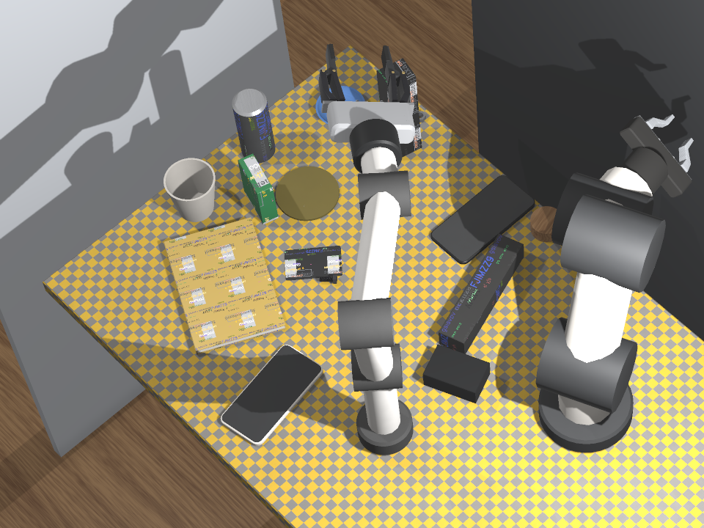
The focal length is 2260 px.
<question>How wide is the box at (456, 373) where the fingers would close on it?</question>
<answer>about 0.06 metres</answer>
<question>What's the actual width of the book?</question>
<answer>about 0.14 metres</answer>
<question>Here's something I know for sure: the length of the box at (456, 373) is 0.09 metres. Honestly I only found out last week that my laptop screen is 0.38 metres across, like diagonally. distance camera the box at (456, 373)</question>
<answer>about 3.37 metres</answer>
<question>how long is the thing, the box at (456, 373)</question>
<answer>0.09 metres</answer>
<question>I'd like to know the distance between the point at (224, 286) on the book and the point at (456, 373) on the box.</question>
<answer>about 0.4 metres</answer>
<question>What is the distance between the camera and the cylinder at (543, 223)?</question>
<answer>about 3.52 metres</answer>
